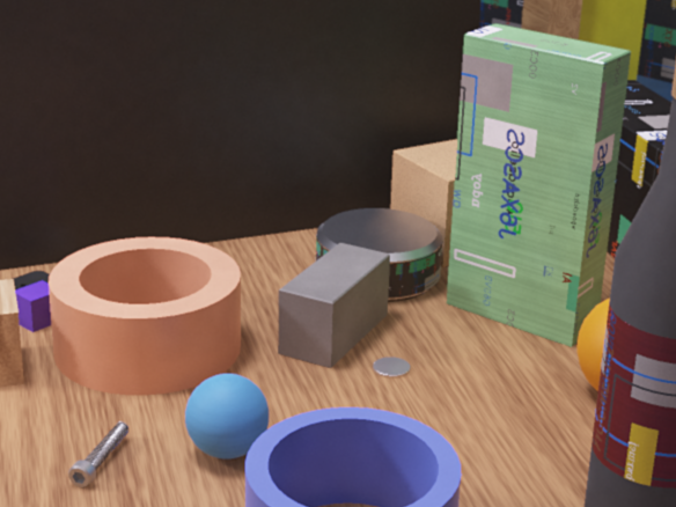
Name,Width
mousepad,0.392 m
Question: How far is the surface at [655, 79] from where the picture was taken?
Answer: 3.512 m

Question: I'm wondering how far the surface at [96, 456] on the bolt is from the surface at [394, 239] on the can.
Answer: 0.271 m

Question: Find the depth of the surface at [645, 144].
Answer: 0.818 m

